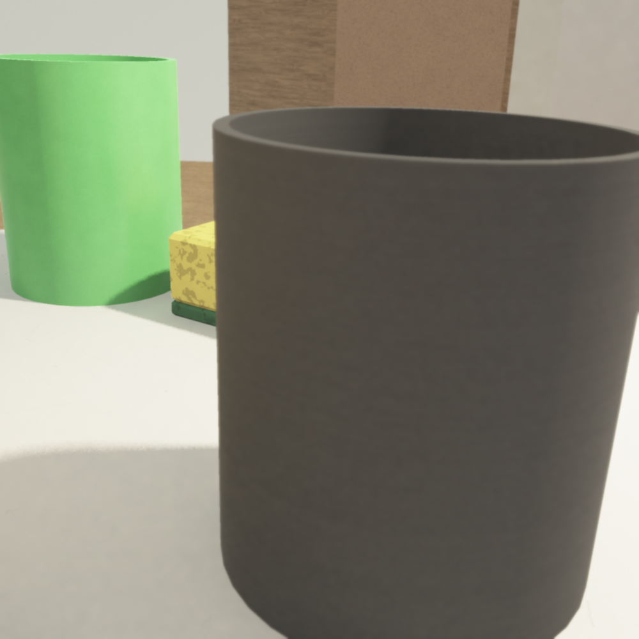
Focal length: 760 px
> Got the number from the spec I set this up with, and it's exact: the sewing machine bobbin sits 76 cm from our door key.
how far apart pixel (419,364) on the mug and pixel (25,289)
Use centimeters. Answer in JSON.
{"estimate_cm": 25.2}
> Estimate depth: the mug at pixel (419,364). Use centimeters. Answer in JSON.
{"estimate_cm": 11.9}
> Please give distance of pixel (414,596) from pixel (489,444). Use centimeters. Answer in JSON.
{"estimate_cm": 3.2}
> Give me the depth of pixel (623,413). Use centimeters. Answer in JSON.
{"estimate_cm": 24.4}
